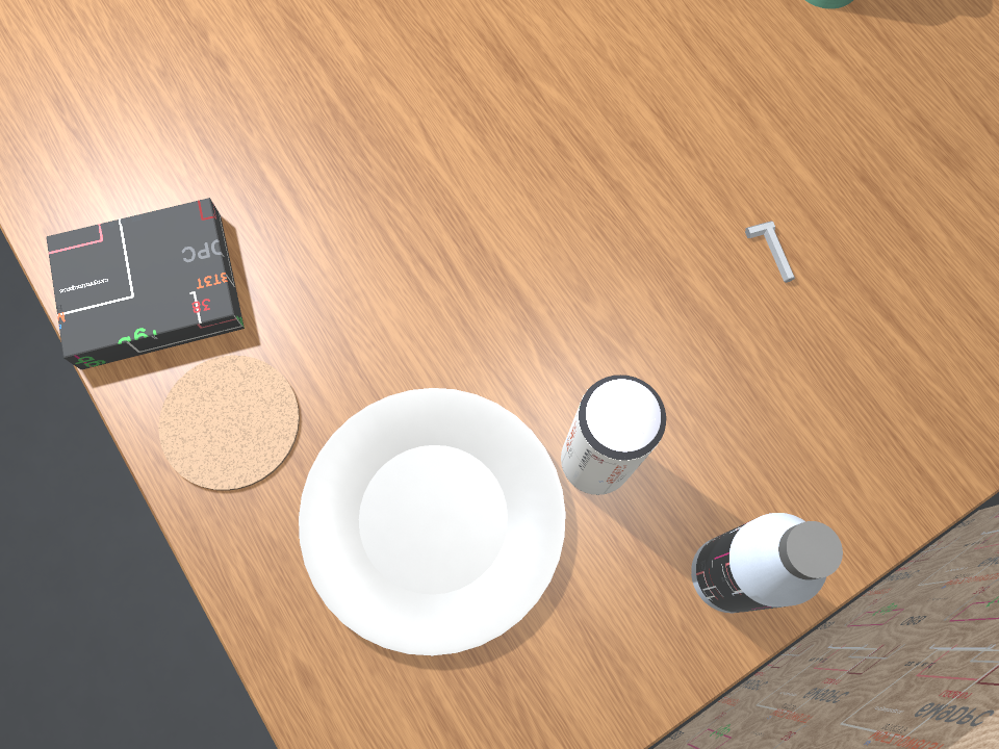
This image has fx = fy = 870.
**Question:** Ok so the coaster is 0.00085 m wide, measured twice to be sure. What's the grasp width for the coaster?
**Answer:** 0.00085 m can't be right. It looks like about 0.102 m.

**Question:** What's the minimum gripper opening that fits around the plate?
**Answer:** 0.188 m wide.

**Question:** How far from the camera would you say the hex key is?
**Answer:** About 0.693 m from the camera.

